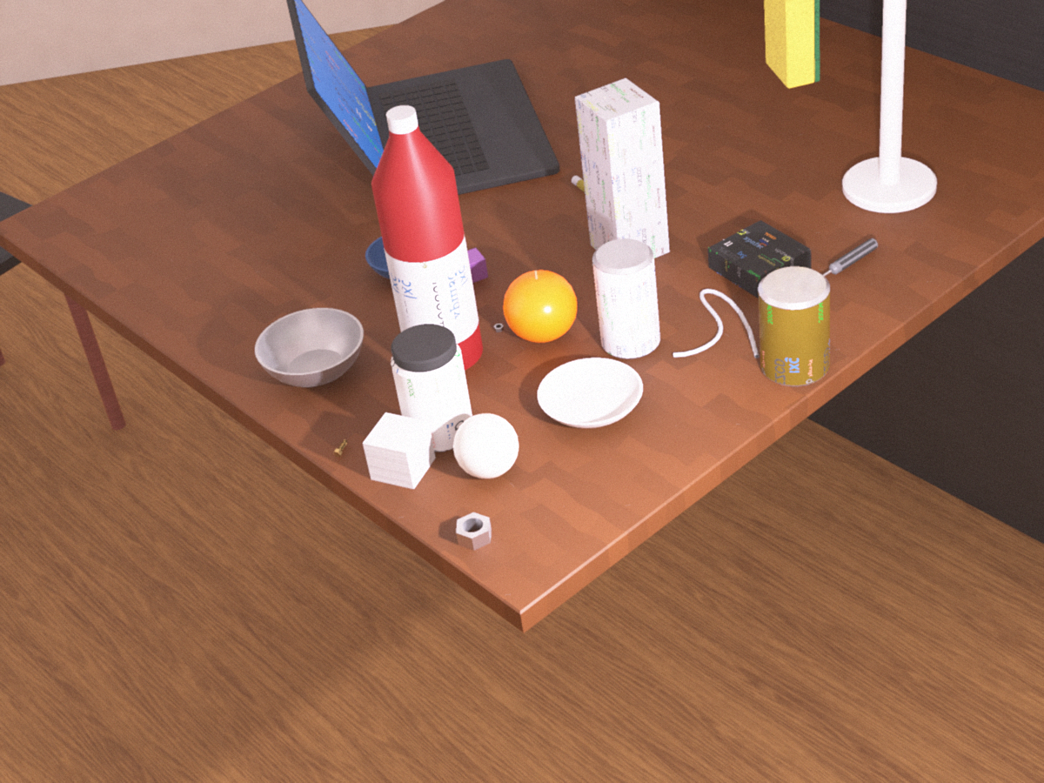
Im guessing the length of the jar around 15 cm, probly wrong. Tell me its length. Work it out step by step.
Depth ≈ 170.7 cm
Endpoints: (420, 325), (442, 451)
Span in the image = sqrt((442 - 420)^2 + (451 - 325)^2) = 128 px
Focal length ≈ 1640 px
Real span = depth * span in the image / focal length = 170.7 * 128 / 1640 = 13.3 cm
